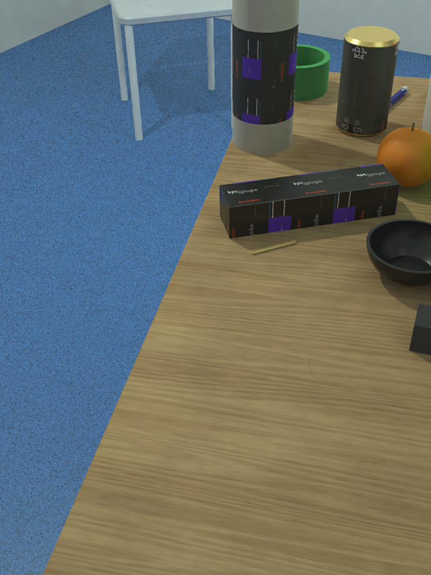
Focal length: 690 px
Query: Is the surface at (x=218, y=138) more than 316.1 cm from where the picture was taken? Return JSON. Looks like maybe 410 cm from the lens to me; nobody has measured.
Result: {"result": false}
